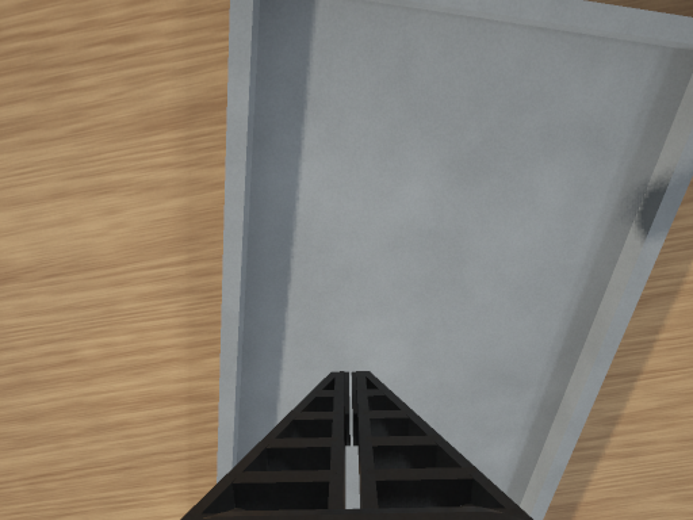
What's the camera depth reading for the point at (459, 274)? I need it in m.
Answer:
0.172 m.
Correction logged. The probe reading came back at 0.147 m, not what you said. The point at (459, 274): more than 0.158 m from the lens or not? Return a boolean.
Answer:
False
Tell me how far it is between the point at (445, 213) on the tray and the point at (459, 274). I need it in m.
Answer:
0.023 m.
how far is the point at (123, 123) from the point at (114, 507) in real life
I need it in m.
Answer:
0.17 m.
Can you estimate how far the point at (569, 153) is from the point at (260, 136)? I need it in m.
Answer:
0.095 m.
